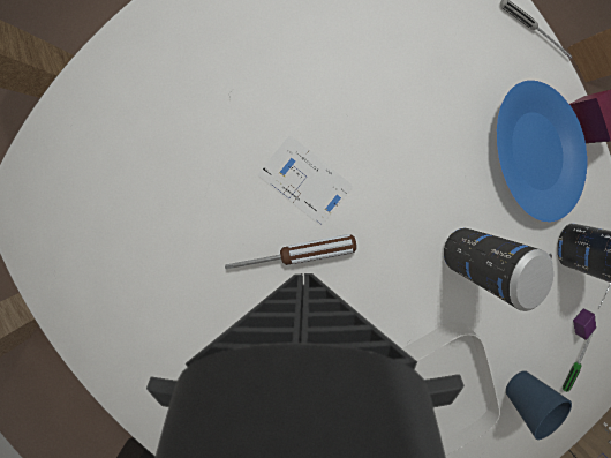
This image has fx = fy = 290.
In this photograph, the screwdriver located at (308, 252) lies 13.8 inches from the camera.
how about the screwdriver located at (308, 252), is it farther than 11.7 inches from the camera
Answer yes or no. Yes.
